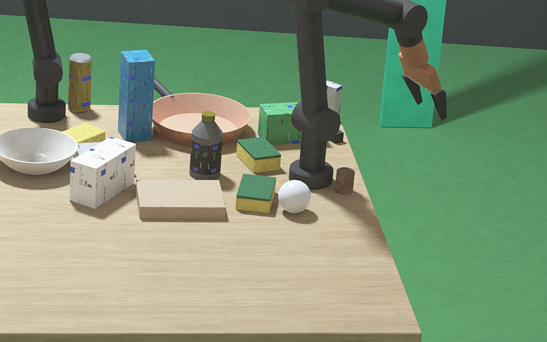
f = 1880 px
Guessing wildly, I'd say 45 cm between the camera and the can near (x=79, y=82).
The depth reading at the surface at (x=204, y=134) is 410 cm.
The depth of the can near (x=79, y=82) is 439 cm.
